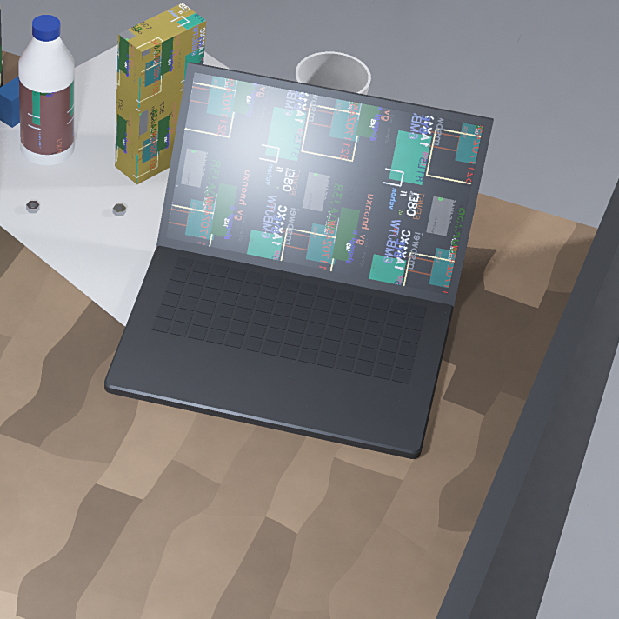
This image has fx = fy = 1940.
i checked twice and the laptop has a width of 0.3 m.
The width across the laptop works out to 0.3 m.
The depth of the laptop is 1.9 m.
